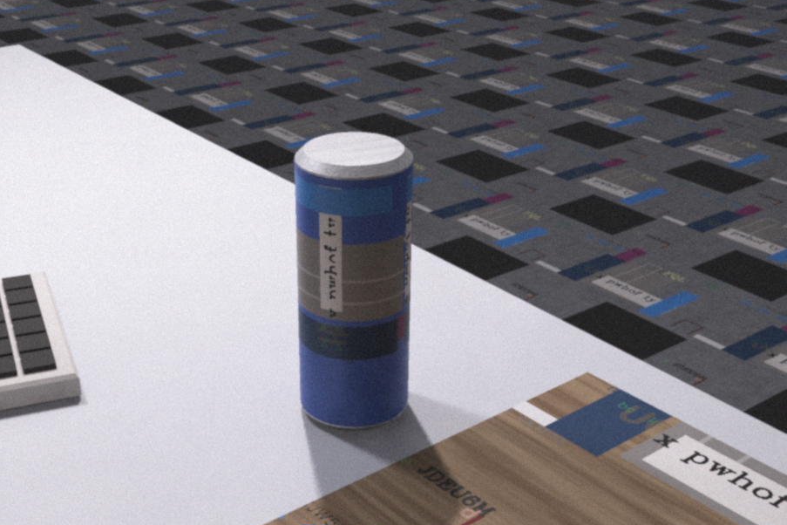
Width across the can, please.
5.1 centimetres.
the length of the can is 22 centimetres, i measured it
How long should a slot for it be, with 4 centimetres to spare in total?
26 centimetres.
